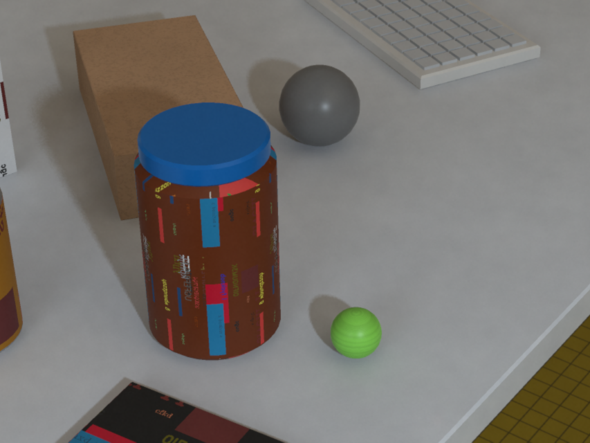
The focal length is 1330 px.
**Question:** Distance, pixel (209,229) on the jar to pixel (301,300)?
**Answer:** ~14 cm

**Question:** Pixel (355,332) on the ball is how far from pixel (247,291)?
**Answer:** ~7 cm

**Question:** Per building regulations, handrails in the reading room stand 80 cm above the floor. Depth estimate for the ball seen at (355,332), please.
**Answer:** ~85 cm

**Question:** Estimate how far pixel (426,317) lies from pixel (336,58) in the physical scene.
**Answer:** ~40 cm

